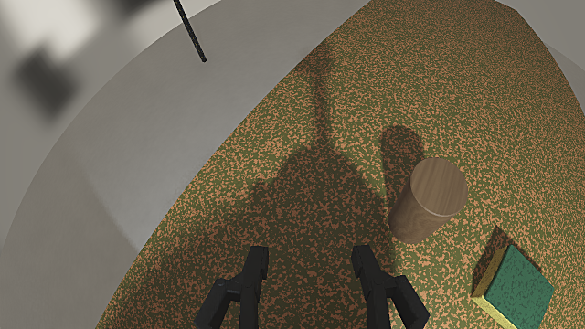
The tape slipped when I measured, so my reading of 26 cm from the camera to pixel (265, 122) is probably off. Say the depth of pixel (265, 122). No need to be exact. I'd estimate 31 cm.
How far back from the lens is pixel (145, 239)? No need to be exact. Estimated at 105 cm.
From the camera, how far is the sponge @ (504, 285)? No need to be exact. Approximately 12 cm.
